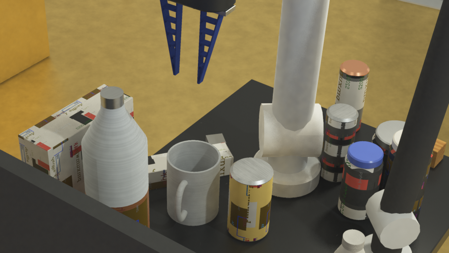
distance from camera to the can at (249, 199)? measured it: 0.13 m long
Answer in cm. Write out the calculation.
Actual size ≈ 13.0 cm (your figure)
Edges: (248, 241), (252, 157)
Apparent size = √((252 − 248)² + (241 − 157)²) = 84 px
Focal length ≈ 820 px
Depth = focal length × actual size / apparent size = 820 × 13.0 / 84 = 126.9 cm
